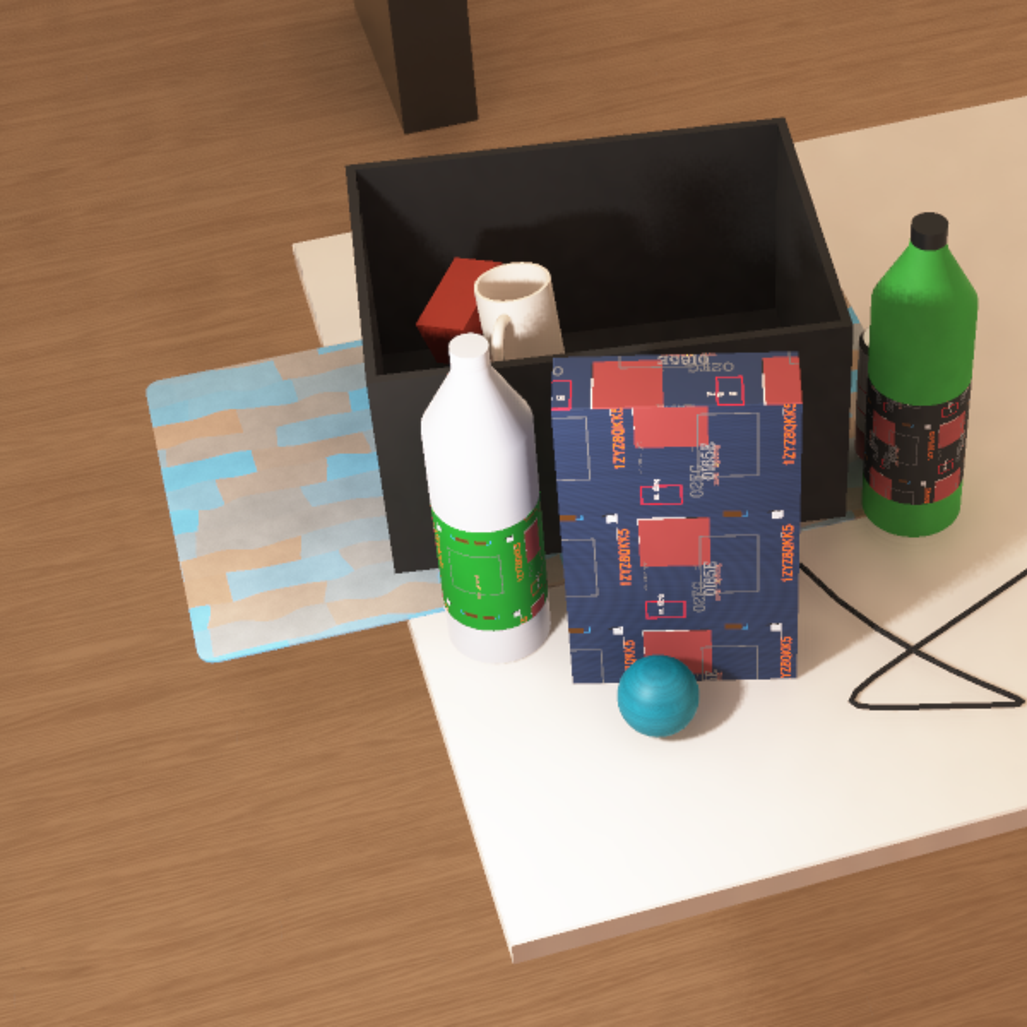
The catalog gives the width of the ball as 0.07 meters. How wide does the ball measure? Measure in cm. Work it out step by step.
True size = 7.0 cm (given)
There's nothing to calculate: the width is 7.0 cm.
